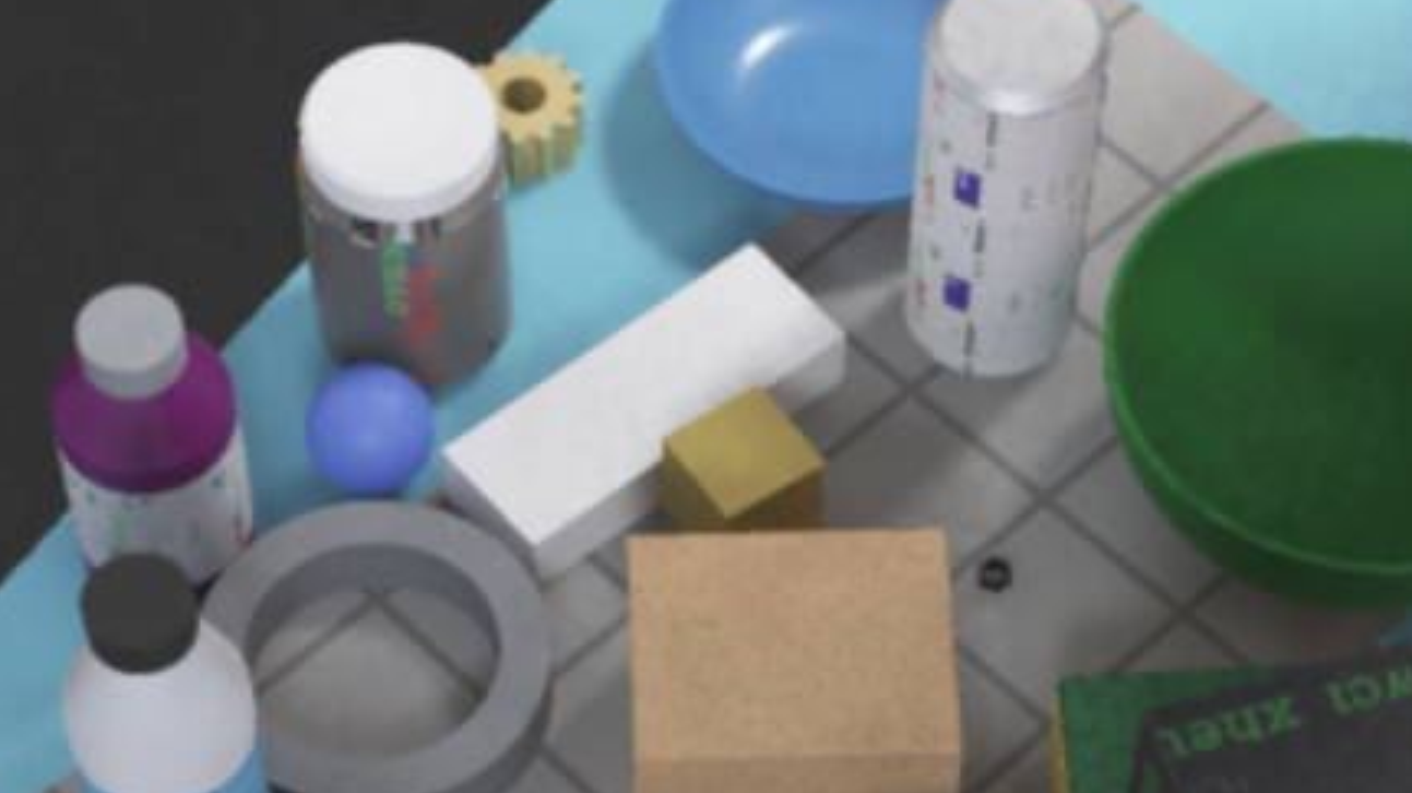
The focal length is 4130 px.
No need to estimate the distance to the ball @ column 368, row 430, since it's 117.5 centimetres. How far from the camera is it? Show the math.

Depth: about 117.5 cm (as stated)
No estimate is needed, so the answer is 117.5 cm.
